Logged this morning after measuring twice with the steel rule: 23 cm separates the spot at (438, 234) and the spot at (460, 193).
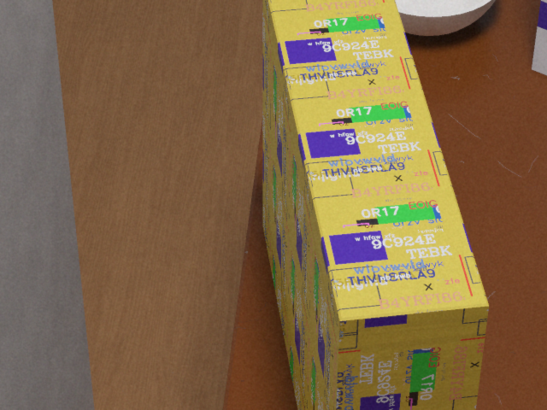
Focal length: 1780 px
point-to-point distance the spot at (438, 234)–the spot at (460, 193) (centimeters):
23
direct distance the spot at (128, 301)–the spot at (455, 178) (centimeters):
105
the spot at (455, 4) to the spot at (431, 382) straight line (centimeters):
37
